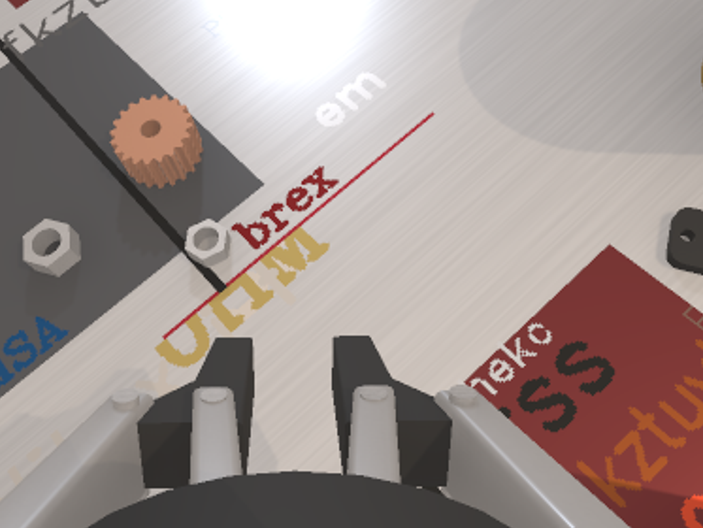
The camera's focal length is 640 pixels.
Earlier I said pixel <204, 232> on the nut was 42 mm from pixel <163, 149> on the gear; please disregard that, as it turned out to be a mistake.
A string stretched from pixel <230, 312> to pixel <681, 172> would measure 146 mm.
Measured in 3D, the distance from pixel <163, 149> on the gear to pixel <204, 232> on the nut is 31 mm.
